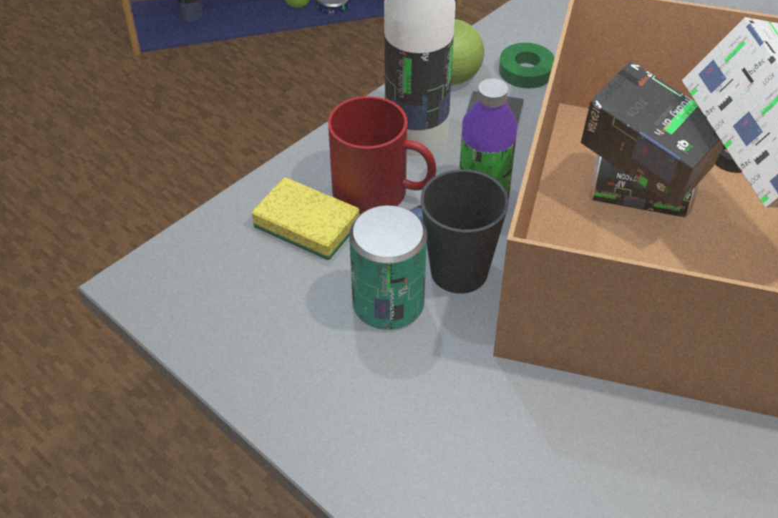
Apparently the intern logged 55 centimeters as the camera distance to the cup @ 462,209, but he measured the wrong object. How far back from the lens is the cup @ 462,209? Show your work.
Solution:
Real size ≈ 12.5 cm
Edges: (460, 169), (477, 289)
Size in the image = sqrt((477 - 460)^2 + (289 - 169)^2) = 121 px
Focal length ≈ 1030 px
Depth = focal length * real size / size in the image = 1030 * 12.5 / 121 = 106.4 cm
